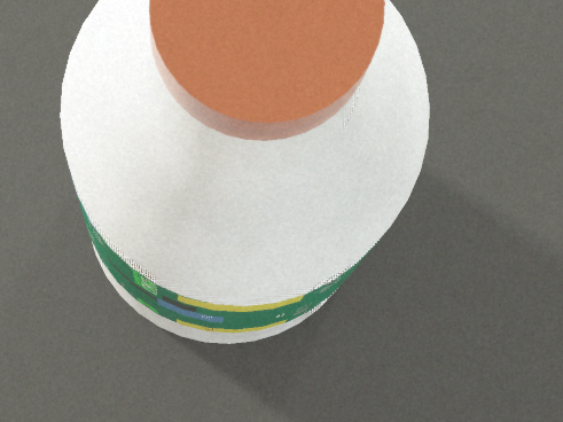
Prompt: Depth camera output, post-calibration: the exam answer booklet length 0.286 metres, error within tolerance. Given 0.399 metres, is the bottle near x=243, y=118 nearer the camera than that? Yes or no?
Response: Yes.

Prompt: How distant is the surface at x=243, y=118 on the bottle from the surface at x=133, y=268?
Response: ~0.117 metres.

